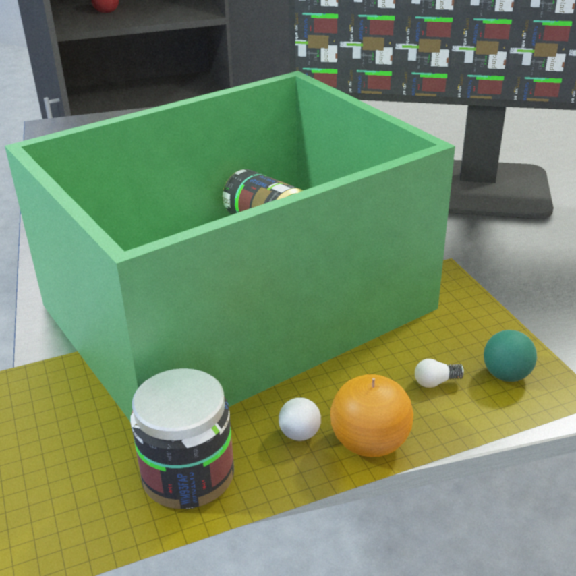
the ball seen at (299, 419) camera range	78.4 centimeters
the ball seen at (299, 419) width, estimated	4.2 centimeters
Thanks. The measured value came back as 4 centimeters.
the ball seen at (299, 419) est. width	4 centimeters
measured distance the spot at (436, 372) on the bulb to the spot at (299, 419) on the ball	16.1 centimeters
